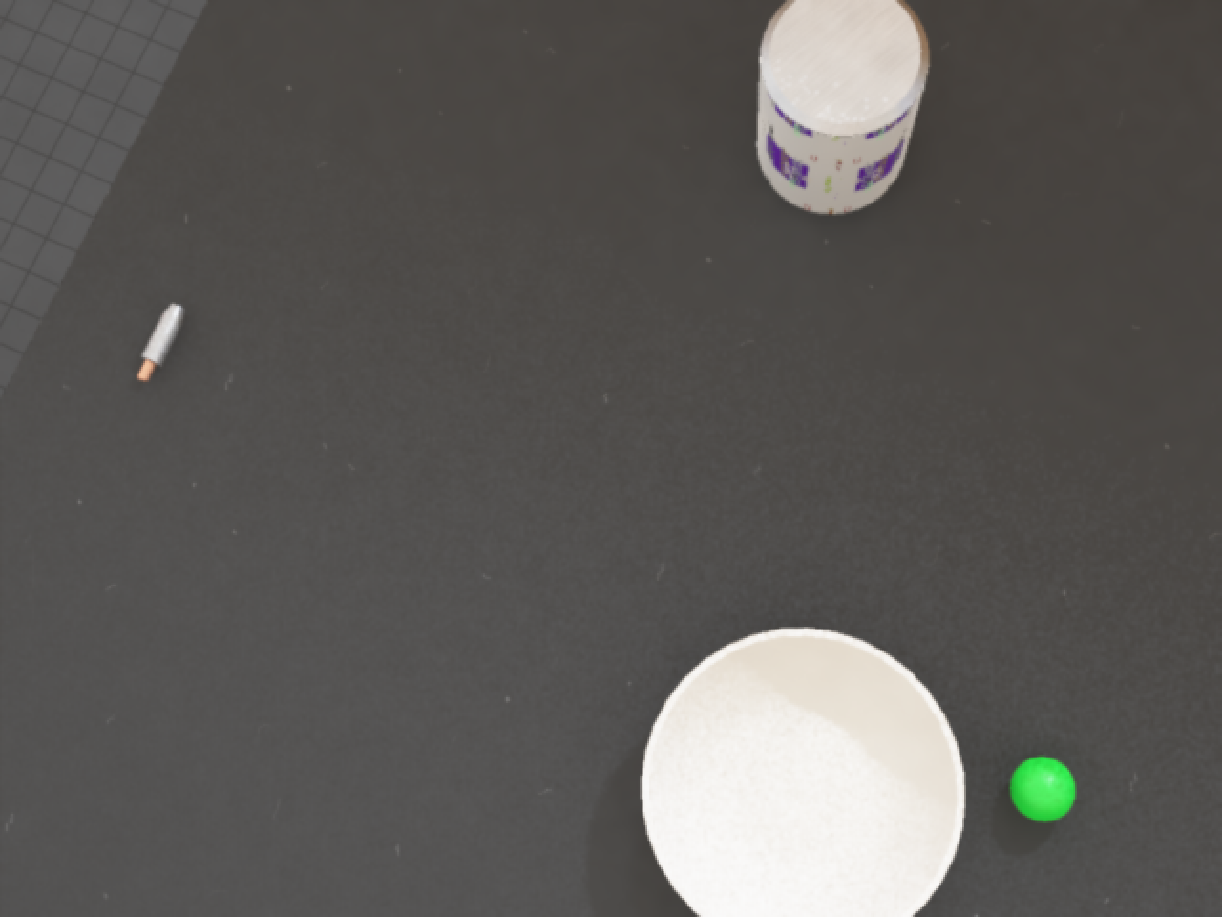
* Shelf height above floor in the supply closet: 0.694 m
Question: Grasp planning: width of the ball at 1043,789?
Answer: 0.028 m

